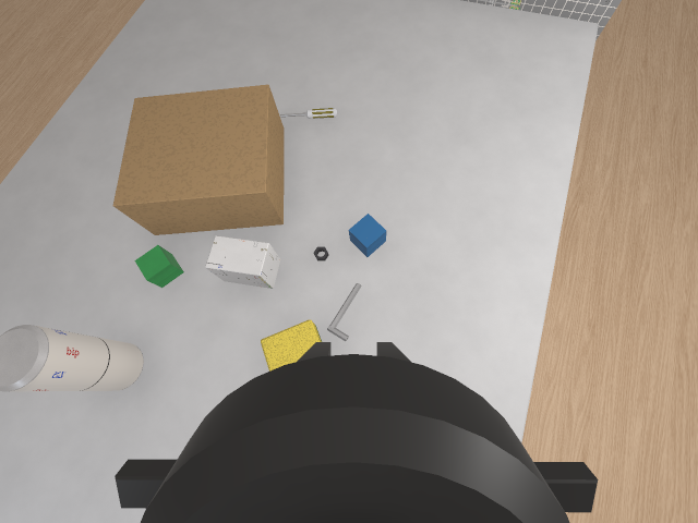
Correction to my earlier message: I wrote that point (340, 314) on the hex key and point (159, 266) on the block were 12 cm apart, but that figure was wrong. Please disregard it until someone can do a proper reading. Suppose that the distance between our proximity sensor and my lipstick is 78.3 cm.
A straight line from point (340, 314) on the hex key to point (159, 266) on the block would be 22.2 cm long.
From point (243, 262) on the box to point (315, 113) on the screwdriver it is 25.4 cm.
